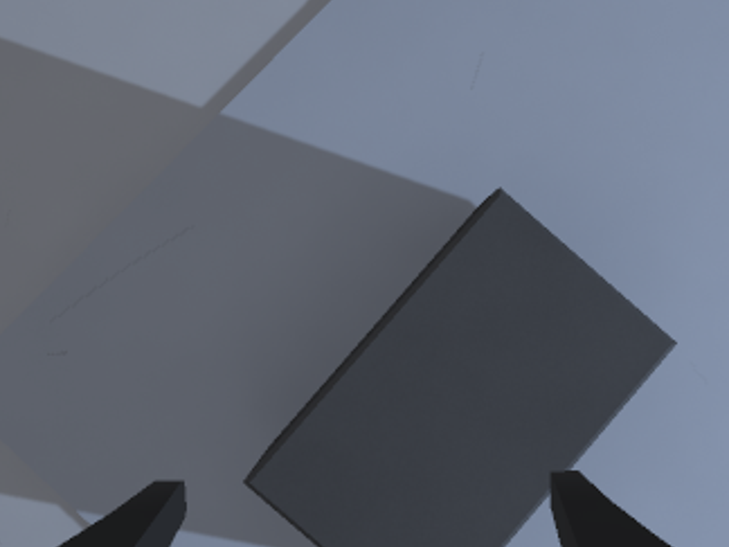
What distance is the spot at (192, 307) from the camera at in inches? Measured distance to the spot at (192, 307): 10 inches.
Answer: The camera is 10 inches from the spot at (192, 307).
